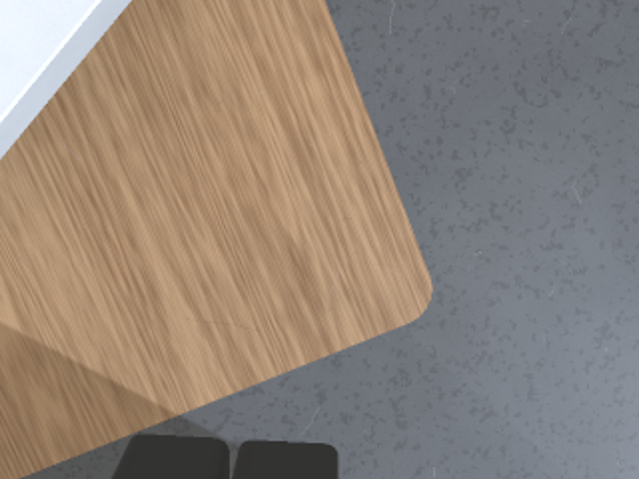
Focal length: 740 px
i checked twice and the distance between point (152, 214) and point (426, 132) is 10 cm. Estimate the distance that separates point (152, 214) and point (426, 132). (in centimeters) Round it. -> 10 cm
